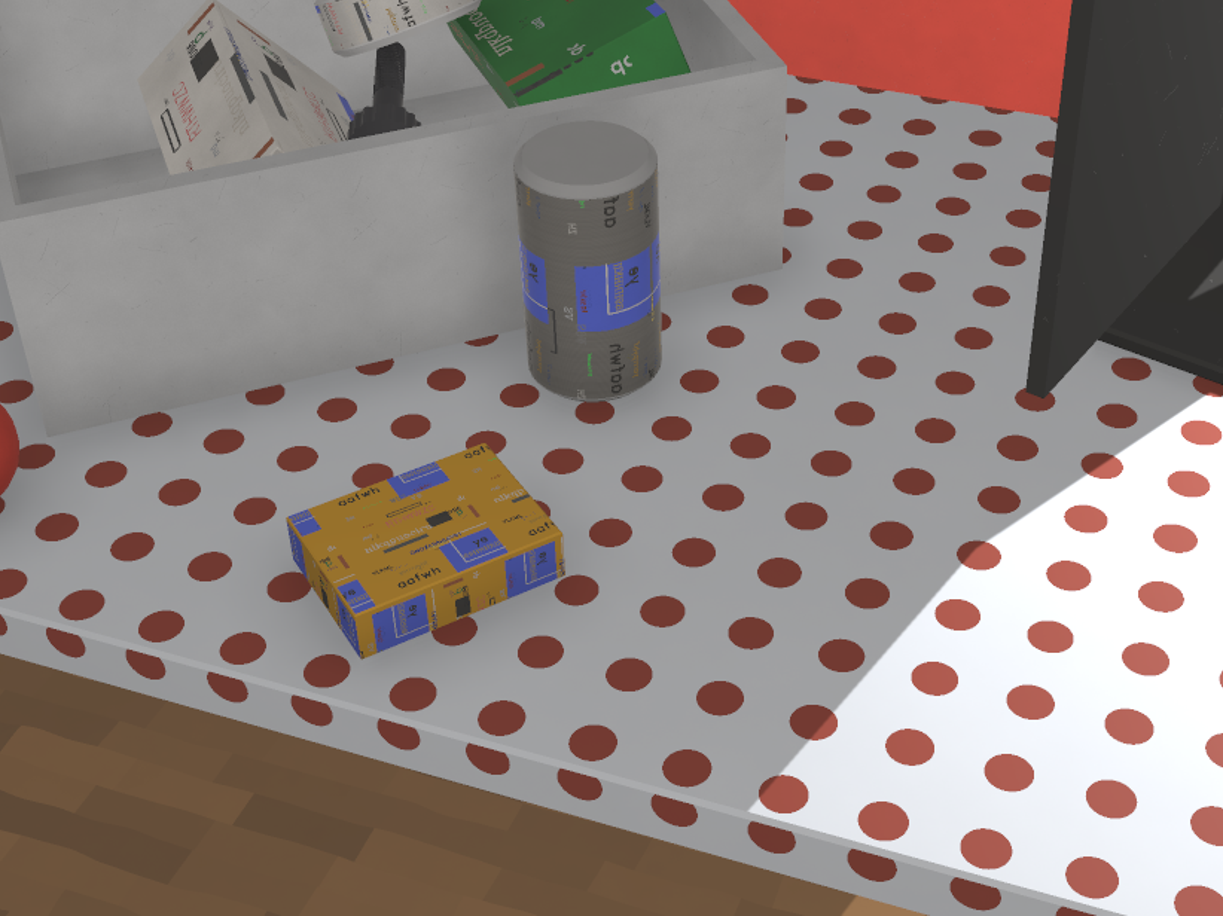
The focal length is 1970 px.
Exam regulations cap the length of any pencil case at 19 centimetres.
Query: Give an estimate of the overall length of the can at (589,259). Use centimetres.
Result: 13.3 cm
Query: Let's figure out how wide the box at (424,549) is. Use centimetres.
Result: 10 cm
